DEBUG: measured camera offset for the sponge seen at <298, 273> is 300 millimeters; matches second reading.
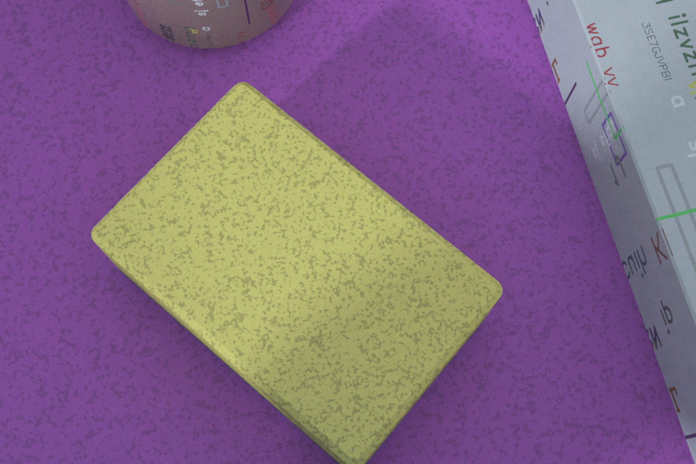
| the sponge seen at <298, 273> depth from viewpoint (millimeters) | 300 |
